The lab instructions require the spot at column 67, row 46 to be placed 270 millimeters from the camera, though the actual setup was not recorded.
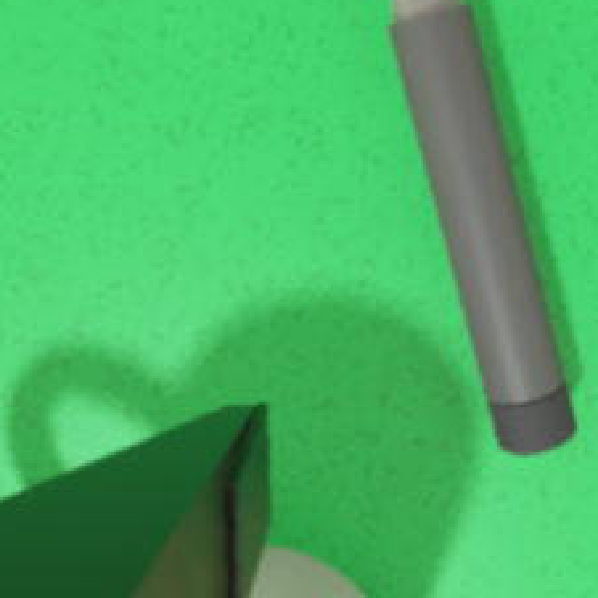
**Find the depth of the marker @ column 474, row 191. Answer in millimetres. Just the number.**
219

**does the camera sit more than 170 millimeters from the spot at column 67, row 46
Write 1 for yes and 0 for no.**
1

